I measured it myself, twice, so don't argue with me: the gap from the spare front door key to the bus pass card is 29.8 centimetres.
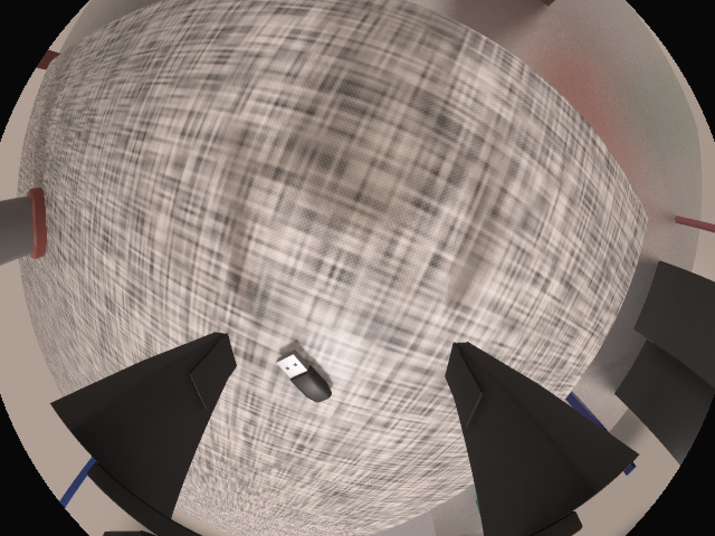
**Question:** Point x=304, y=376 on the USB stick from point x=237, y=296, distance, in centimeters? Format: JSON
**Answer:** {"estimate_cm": 5.2}

